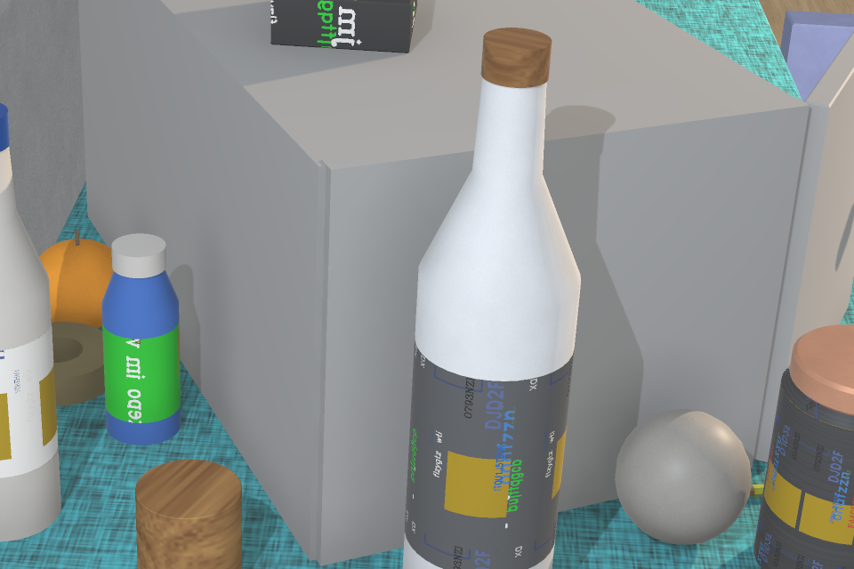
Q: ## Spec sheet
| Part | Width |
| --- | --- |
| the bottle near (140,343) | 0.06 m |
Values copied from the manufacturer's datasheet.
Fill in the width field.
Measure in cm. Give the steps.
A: Real span ≈ 6.0 cm (your figure)
So the width is 6.0 cm.
